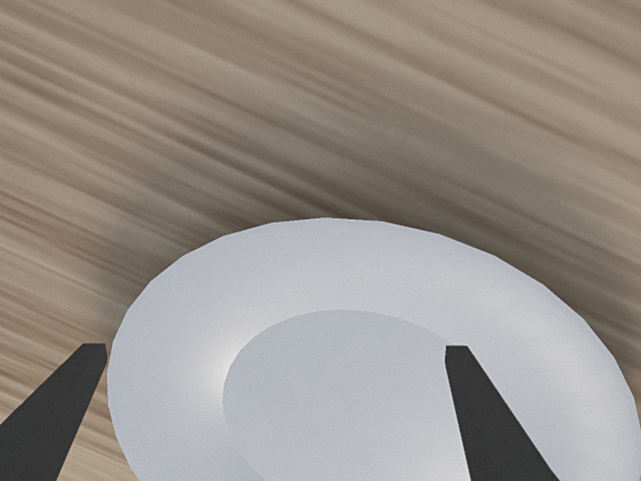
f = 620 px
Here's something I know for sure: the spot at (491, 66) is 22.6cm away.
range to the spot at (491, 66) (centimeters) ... 22.6
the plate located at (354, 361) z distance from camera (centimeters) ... 29.7
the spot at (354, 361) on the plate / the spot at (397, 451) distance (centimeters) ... 6.1
